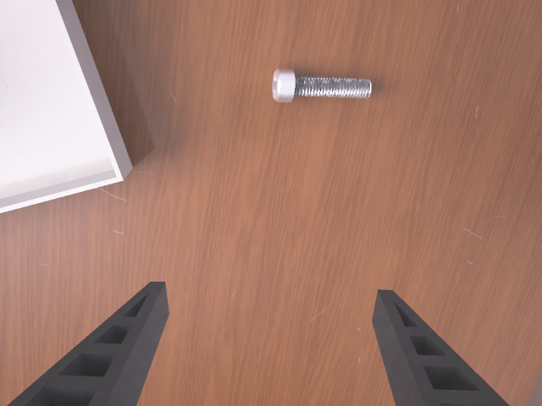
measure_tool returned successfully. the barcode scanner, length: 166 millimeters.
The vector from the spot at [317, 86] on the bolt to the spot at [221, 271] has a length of 137 millimeters.
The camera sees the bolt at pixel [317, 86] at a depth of 214 millimeters.
